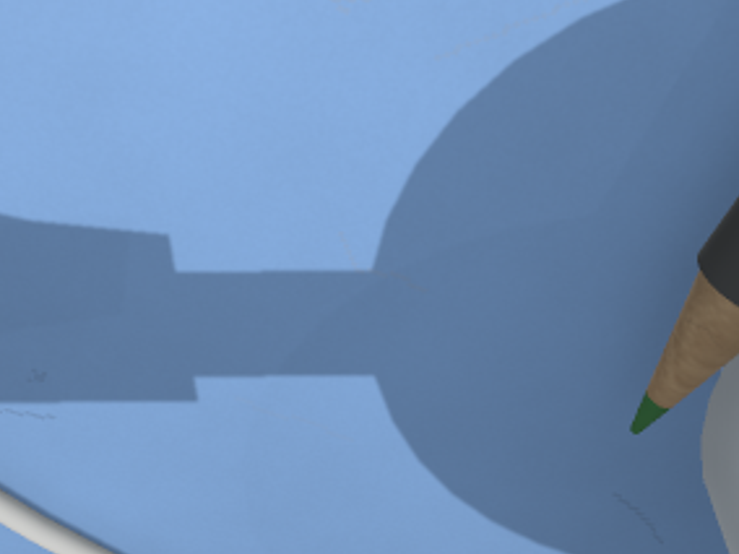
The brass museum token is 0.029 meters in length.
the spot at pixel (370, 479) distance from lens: 0.168 meters.
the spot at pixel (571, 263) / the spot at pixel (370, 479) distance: 0.051 meters.
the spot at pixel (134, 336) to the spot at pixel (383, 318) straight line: 0.036 meters.
